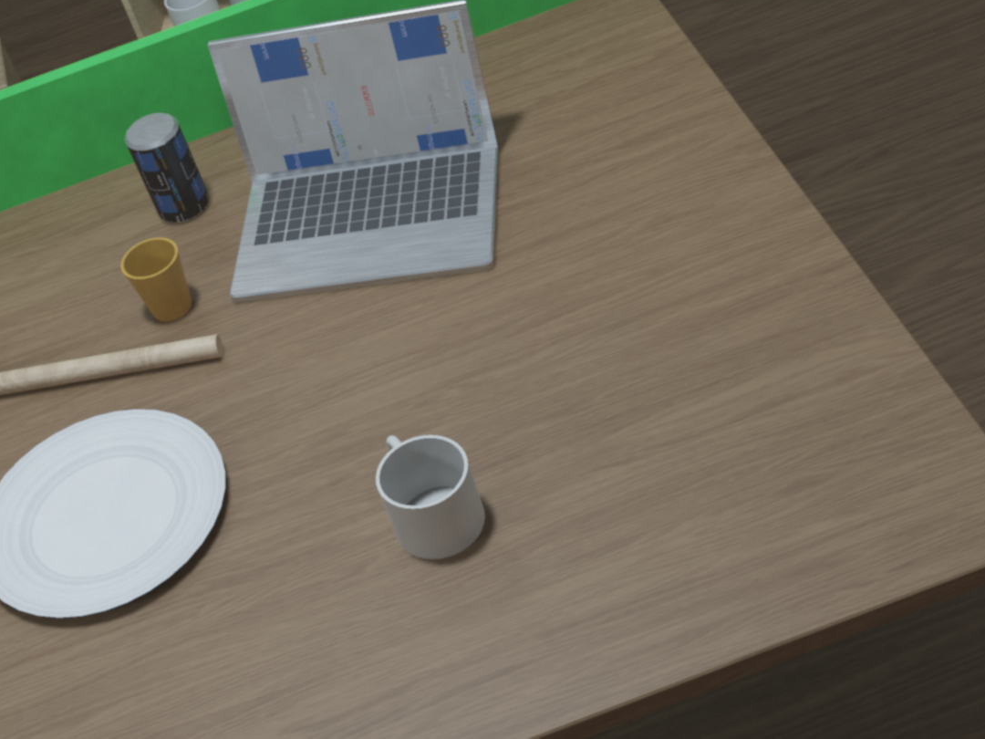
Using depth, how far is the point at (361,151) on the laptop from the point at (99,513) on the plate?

~1.8 feet.

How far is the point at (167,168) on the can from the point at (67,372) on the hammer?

~0.9 feet.

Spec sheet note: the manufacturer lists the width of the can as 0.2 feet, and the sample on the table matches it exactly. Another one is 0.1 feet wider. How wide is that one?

0.3 feet.

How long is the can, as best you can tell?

~0.4 feet.

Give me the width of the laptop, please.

~0.9 feet.

